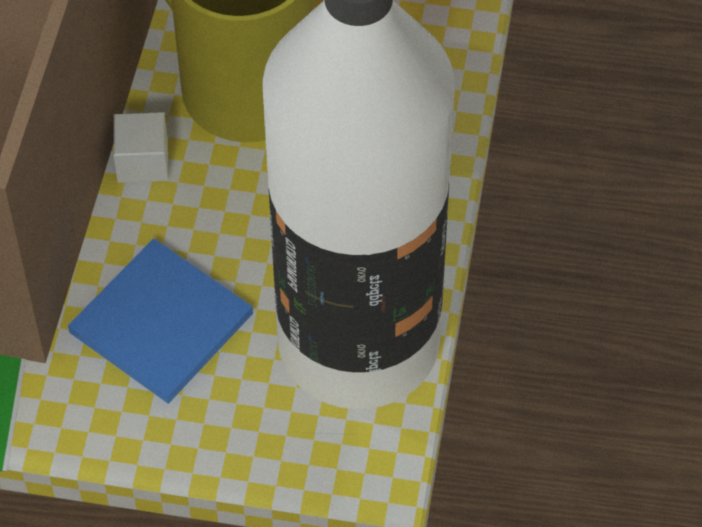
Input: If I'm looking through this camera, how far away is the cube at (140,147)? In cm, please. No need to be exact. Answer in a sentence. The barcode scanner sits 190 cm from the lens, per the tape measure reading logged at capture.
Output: It's about 131 cm away.
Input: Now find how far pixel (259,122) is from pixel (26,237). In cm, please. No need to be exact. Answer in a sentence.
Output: I'd say 20 cm.
